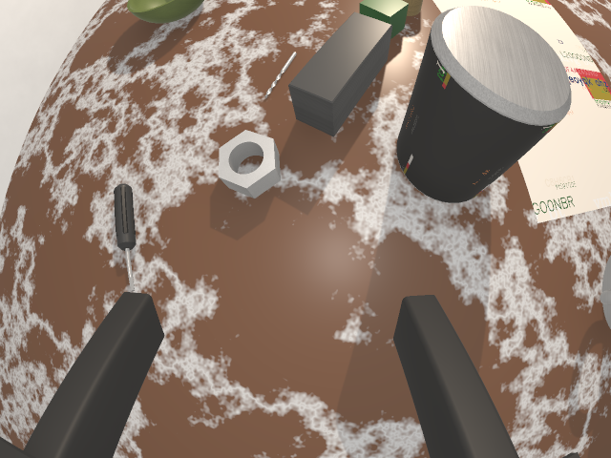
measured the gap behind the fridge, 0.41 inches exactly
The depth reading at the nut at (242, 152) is 8.2 inches.
